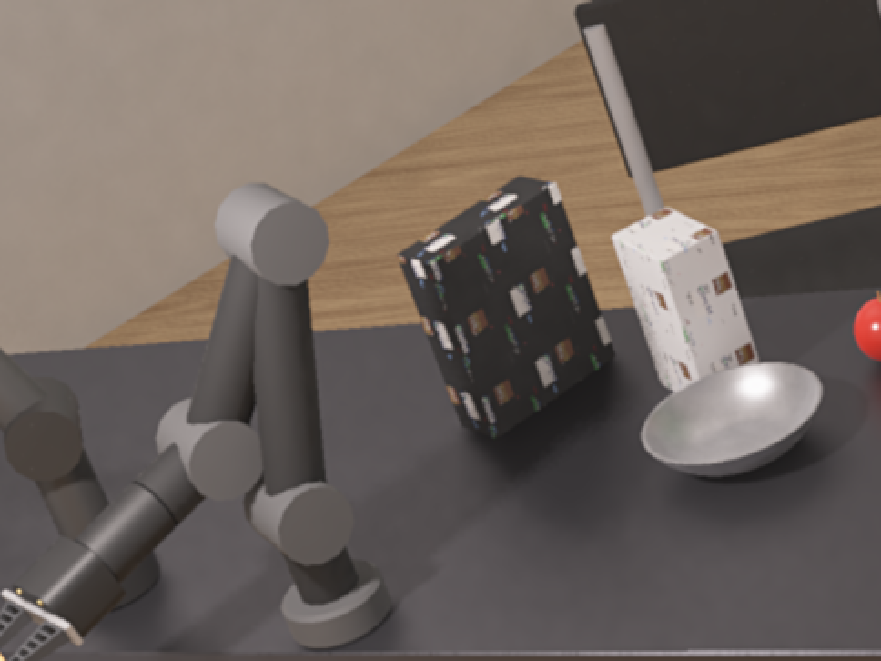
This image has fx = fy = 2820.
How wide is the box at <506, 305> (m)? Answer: 0.17 m
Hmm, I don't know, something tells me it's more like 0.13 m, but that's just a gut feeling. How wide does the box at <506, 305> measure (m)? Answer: 0.17 m
